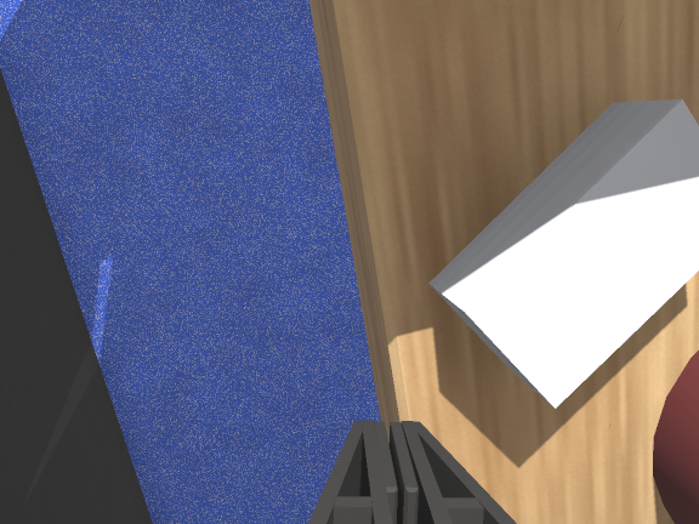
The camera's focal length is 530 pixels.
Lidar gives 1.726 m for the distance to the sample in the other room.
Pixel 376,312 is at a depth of 0.134 m.
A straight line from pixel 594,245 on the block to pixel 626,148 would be 0.02 m long.
